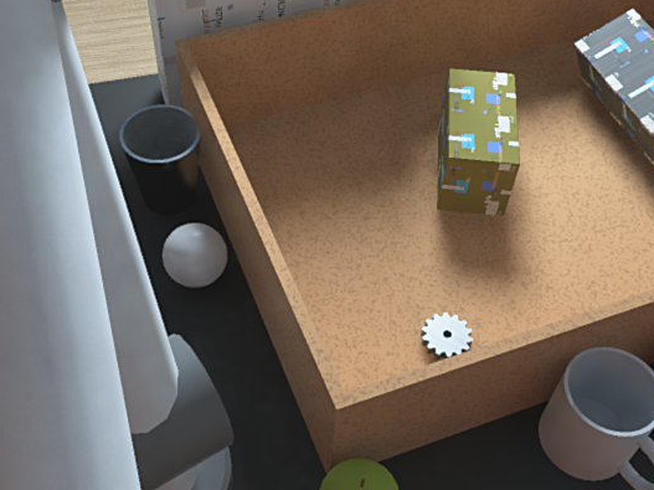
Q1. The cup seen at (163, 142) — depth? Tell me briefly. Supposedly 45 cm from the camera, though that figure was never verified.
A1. Roughly 82.6 cm.

